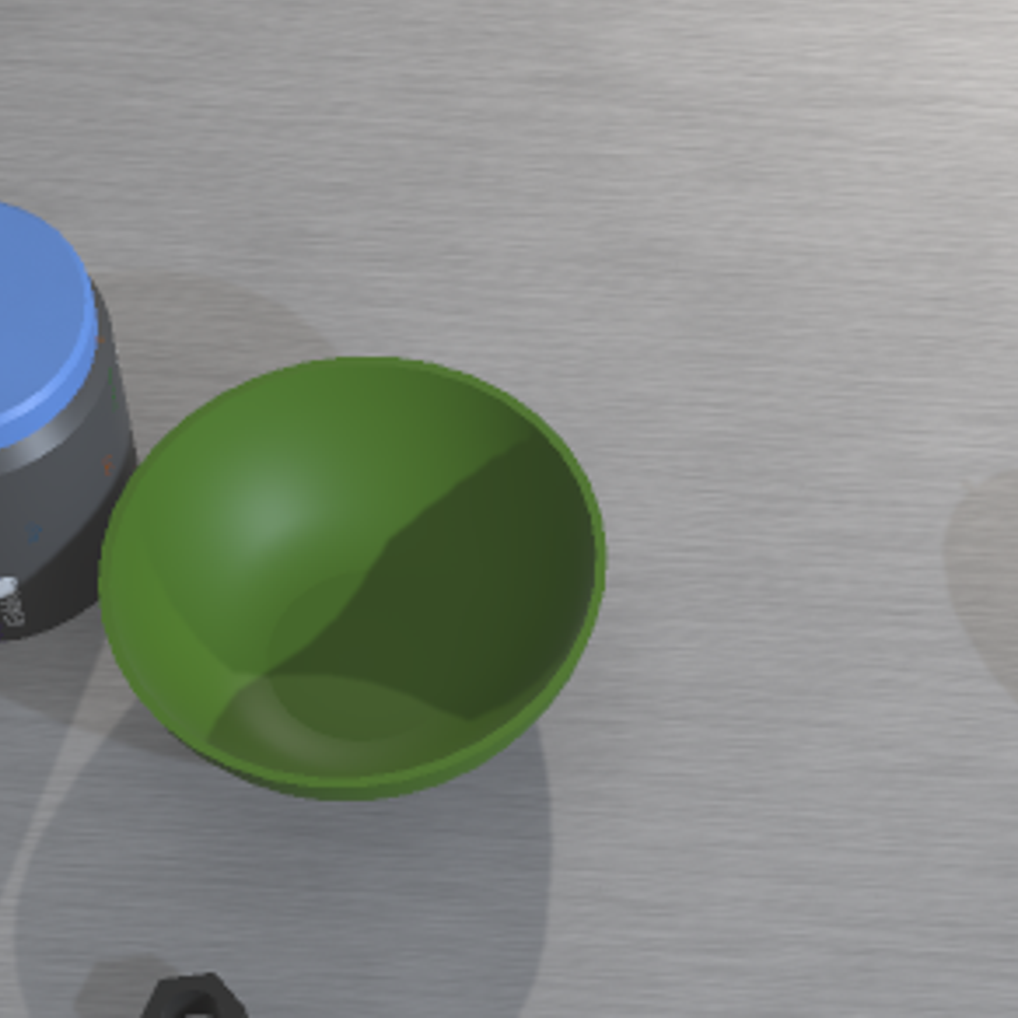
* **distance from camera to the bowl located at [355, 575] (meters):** 2.49
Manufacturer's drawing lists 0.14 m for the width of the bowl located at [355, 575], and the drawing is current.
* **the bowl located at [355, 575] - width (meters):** 0.14
